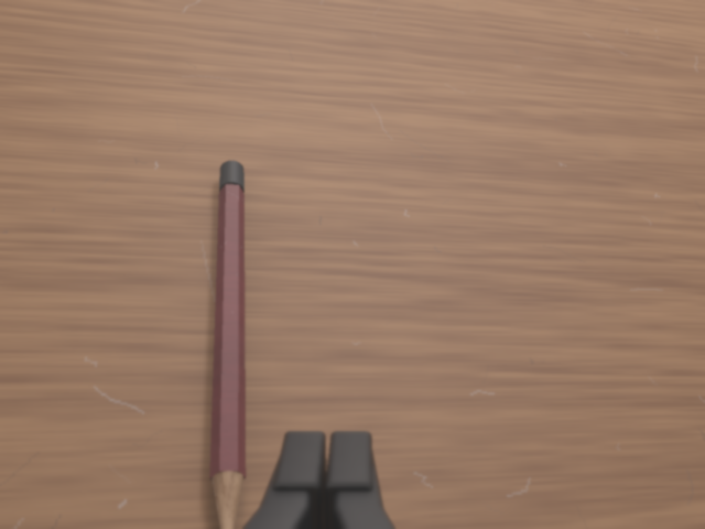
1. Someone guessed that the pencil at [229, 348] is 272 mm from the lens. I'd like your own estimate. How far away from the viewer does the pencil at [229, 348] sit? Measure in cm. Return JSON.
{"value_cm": 20.1}
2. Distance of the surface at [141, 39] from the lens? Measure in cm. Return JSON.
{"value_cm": 32.5}
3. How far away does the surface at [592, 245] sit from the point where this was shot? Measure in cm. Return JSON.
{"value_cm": 28.2}
